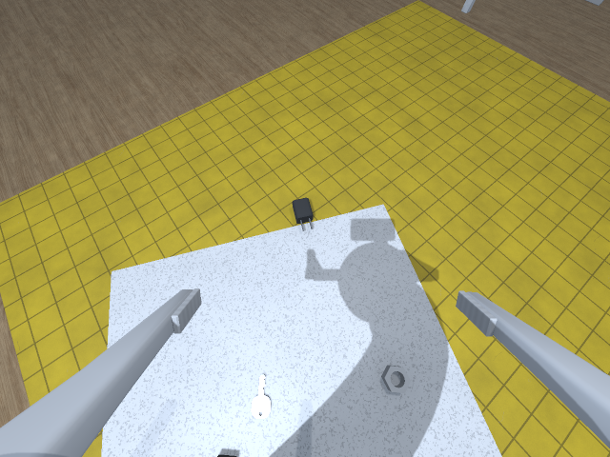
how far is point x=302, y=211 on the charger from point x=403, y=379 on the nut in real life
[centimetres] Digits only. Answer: 24.2
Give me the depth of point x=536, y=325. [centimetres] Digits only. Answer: 31.6
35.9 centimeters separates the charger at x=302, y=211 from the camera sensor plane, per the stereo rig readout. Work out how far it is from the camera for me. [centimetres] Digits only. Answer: 35.9
